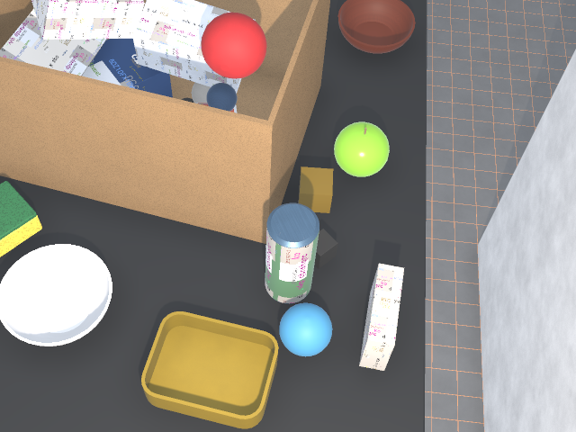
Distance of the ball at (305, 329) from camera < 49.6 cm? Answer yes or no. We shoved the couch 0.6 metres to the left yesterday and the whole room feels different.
no
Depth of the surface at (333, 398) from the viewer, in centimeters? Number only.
80.2
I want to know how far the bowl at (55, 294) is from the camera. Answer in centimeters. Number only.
84.8
